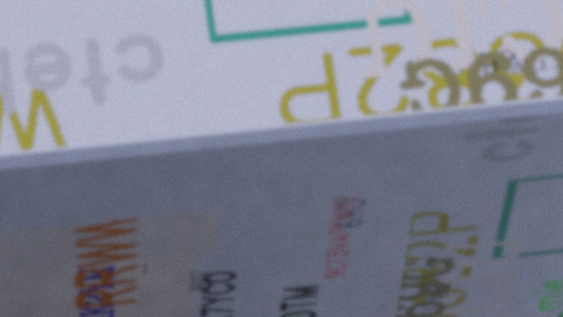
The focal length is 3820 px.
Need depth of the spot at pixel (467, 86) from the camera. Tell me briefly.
Looks like 304 millimeters.

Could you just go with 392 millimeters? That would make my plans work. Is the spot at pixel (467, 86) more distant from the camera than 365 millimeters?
no

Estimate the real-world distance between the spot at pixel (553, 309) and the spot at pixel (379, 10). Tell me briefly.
Around 47 millimeters, point to point.

